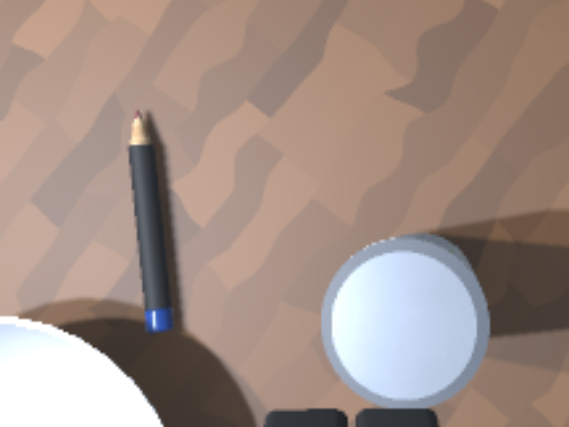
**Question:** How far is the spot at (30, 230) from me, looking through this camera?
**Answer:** 41.4 centimetres.

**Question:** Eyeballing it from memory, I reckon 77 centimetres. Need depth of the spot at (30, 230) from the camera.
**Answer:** 41.4 centimetres.

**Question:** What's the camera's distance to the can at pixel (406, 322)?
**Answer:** 24 centimetres.

